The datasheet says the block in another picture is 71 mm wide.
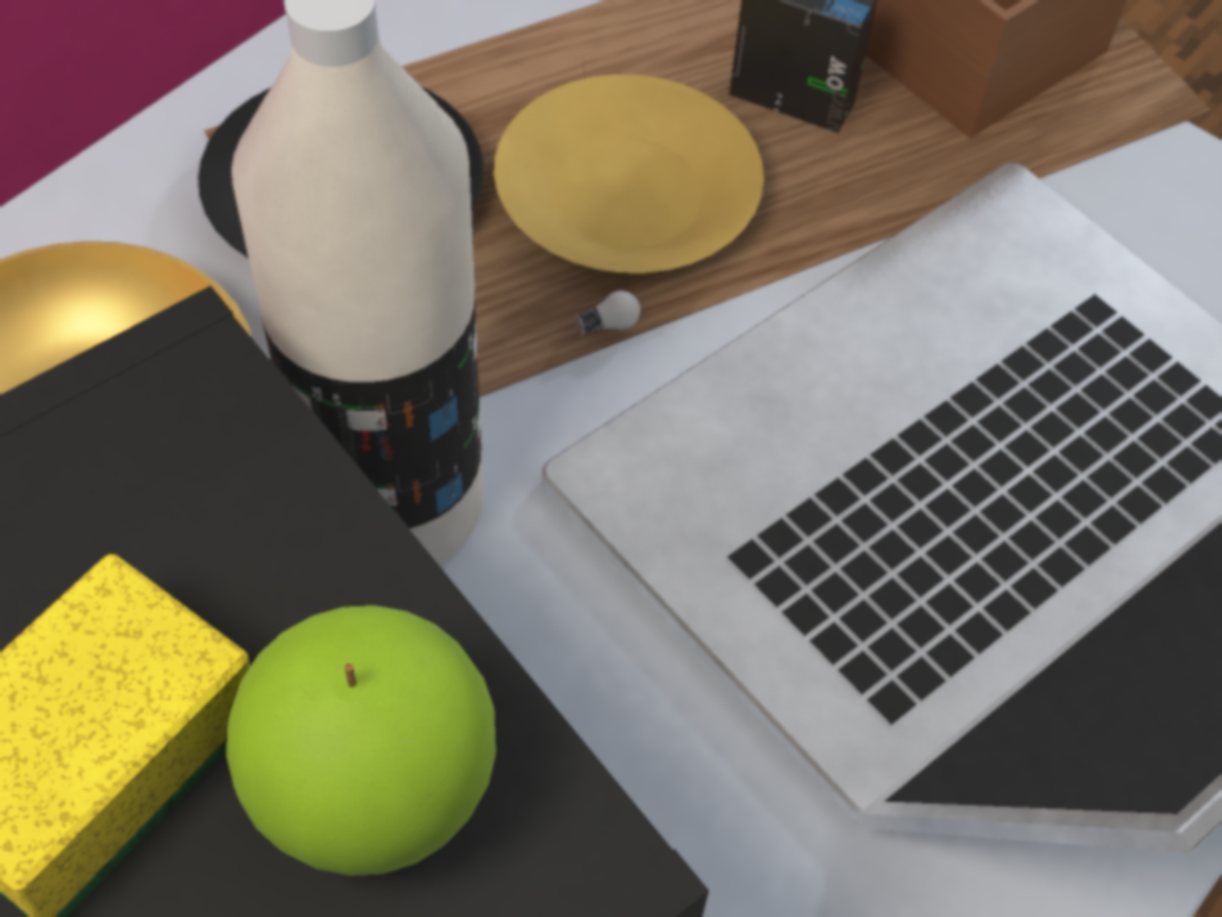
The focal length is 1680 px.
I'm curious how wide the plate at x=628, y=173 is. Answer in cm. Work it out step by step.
Distance ≈ 92.2 cm
Opposite edges: (495, 173), (762, 173)
Span in the image = 762 - 495 = 267 px
Real span = distance · span in the image / focal length = 92.2 · 267 / 1680 = 14.7 cm
